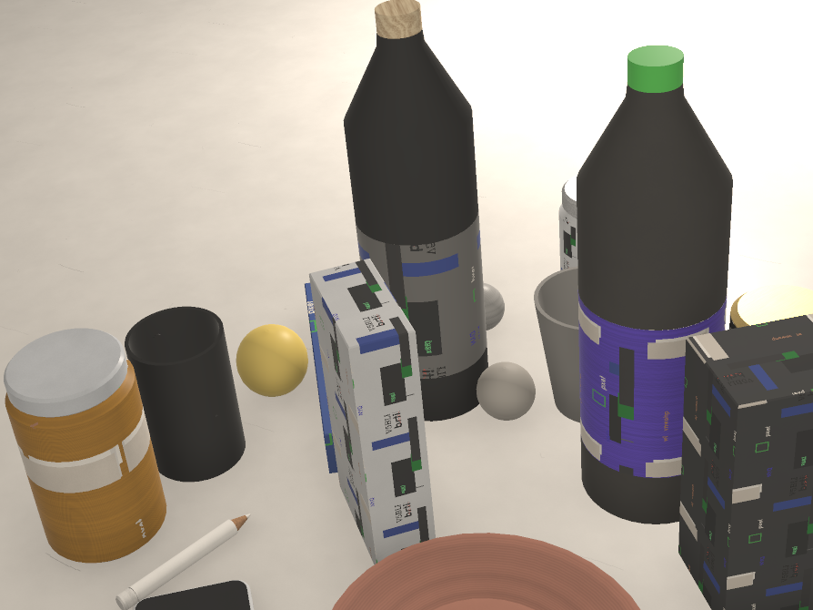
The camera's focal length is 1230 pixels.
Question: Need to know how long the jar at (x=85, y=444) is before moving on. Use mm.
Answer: 159 mm

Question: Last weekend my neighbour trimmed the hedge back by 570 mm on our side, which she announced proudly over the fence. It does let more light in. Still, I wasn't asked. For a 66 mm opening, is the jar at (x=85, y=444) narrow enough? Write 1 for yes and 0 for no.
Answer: 0

